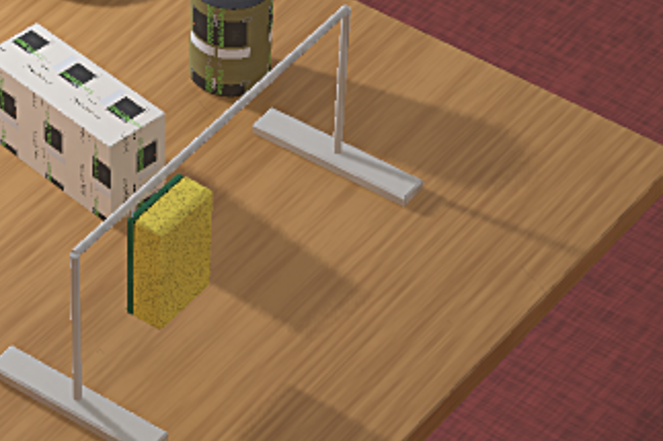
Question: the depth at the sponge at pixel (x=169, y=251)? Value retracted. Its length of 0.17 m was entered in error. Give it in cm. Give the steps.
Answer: True size ≈ 11.5 cm
Edges: (169, 181), (169, 321)
Size in pixels = 321 − 181 = 140 px
Focal length ≈ 2900 px
Depth = focal length × true size / size in pixels = 2900 × 11.5 / 140 = 238.2 cm
